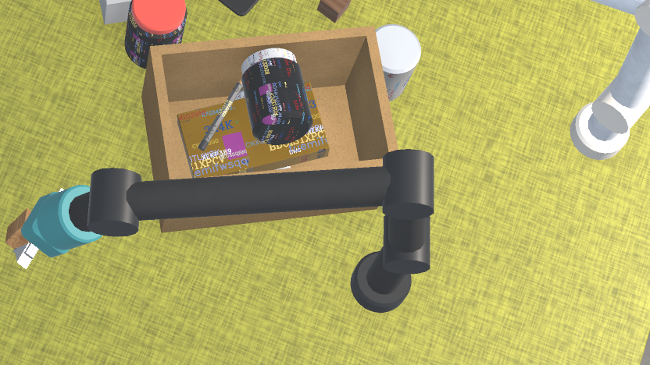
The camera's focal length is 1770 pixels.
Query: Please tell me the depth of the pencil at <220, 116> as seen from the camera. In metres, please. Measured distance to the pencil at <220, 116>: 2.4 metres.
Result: 2.4 metres.
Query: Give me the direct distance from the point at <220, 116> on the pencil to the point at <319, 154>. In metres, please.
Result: 0.15 metres.
